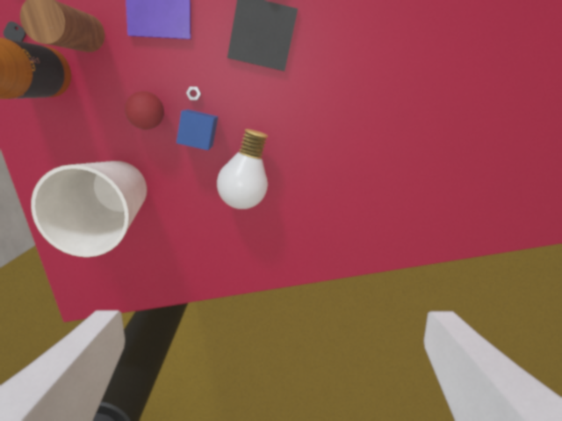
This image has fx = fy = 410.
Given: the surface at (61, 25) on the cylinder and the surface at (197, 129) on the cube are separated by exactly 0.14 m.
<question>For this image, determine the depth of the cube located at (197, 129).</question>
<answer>0.41 m</answer>
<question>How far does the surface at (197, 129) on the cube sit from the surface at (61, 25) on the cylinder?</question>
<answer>0.14 m</answer>
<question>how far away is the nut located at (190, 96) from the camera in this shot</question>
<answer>0.427 m</answer>
